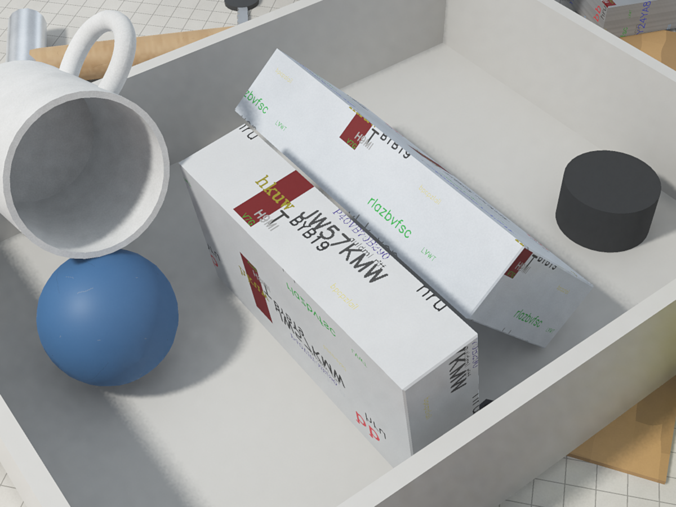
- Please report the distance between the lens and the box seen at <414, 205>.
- Approximately 45.6 centimeters
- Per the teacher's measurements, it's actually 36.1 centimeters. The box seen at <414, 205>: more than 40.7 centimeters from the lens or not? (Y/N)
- N
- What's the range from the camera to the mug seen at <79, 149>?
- Approximately 42.1 centimeters
